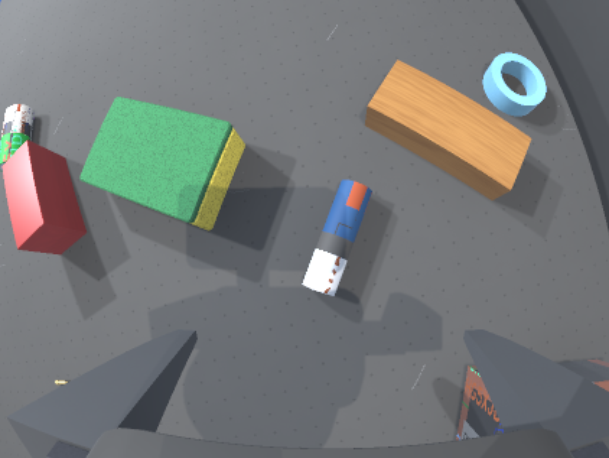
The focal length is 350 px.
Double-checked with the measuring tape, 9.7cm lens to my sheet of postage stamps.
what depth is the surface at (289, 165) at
Approx. 23.8cm.
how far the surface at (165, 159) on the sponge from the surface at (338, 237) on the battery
Approx. 11.9cm.
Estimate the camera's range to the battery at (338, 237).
Approx. 20.6cm.
